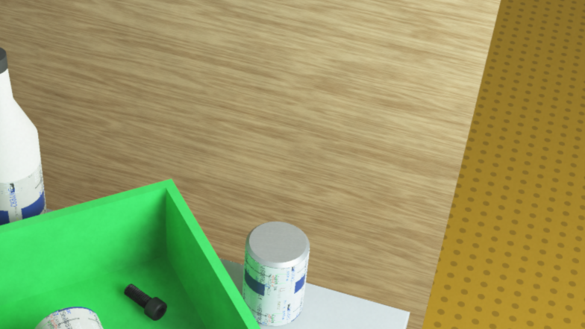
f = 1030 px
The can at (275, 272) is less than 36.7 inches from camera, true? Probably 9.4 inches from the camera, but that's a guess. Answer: no
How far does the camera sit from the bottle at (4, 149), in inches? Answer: 45 inches
